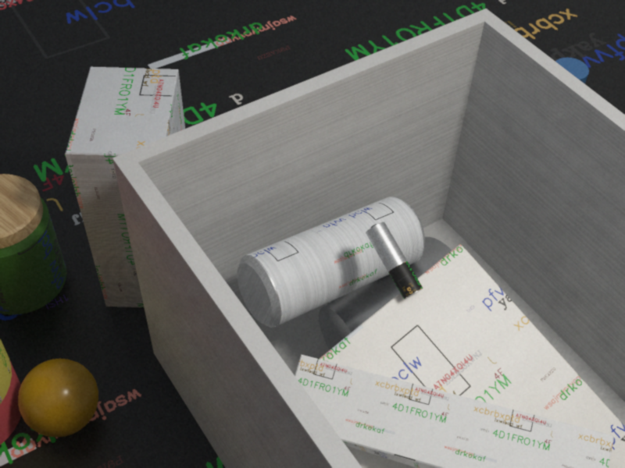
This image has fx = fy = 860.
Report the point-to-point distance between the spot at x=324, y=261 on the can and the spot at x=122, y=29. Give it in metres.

0.511 m.

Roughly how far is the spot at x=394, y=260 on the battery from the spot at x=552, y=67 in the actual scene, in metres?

0.181 m.

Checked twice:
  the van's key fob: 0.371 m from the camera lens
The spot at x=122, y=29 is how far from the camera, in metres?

0.967 m.

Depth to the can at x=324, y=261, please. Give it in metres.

0.581 m.

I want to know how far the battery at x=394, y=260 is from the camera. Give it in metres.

0.543 m.

